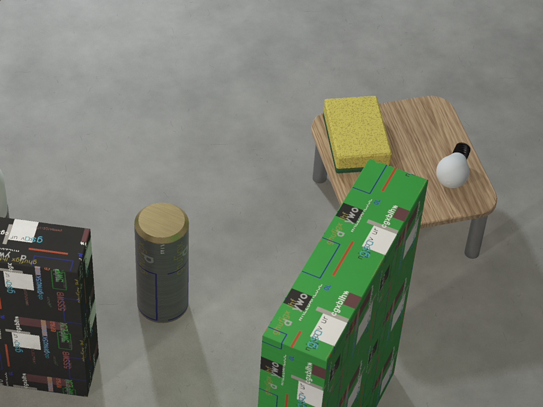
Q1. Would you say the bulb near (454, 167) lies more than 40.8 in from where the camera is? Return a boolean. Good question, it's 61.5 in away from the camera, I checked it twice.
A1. true

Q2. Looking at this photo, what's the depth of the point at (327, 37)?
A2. 73.4 in

